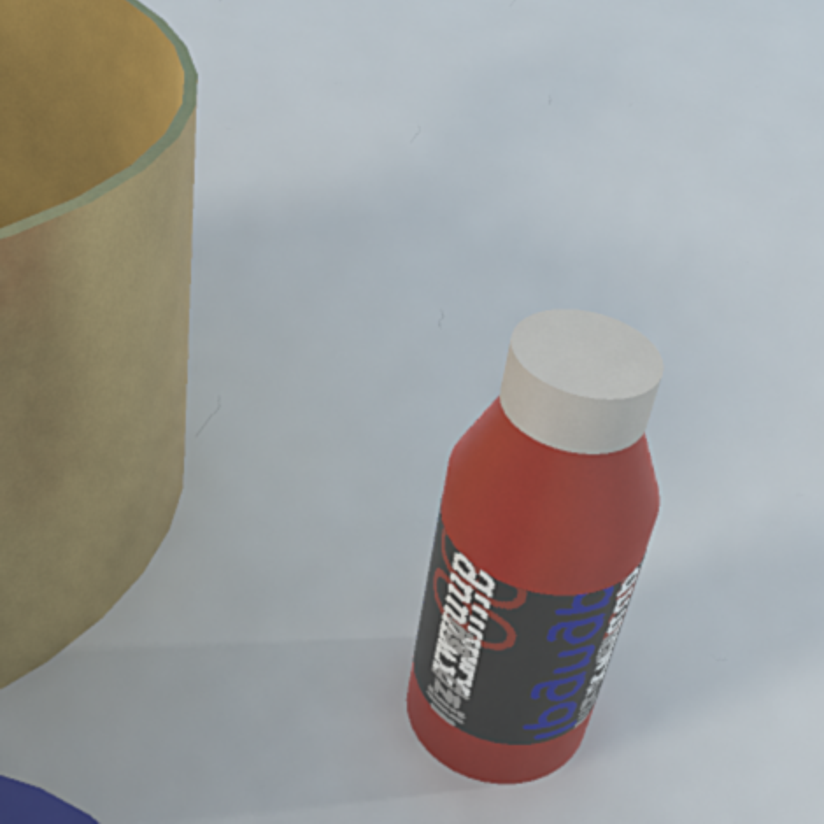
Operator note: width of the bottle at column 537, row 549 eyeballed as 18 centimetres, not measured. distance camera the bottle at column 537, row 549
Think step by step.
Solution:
True size ~ 4.3 cm
Edges: (438, 515), (637, 578)
Size in the image = sqrt((637 - 438)**2 + (578 - 515)**2) = 209 px
Focal length ~ 1120 px
Distance from the camera = focal length * true size / size in the image = 1120 * 4.3 / 209 = 23.0 cm
